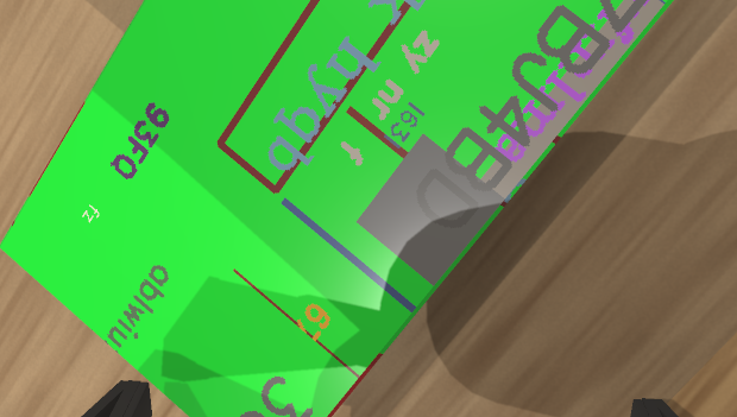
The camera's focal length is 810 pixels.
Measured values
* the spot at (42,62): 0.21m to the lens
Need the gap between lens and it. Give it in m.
0.21
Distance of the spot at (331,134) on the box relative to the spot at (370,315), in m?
0.037
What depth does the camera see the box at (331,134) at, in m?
0.161
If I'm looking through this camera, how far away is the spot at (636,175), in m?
0.171
